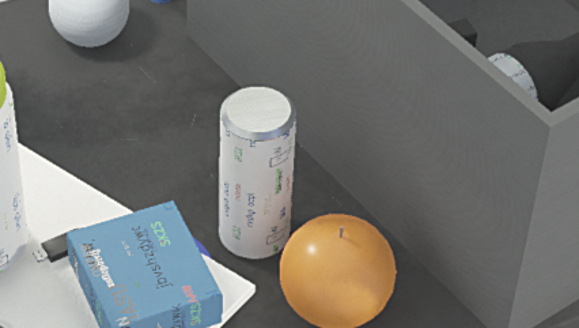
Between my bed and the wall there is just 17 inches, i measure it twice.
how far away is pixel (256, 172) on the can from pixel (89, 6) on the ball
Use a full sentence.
The Euclidean distance from pixel (89, 6) on the ball to pixel (256, 172) on the can measures 10.4 inches.
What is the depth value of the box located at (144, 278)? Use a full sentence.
The depth of the box located at (144, 278) is 38 inches.
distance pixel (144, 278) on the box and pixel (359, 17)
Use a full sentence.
Going straight from pixel (144, 278) on the box to pixel (359, 17) covers 11.9 inches.
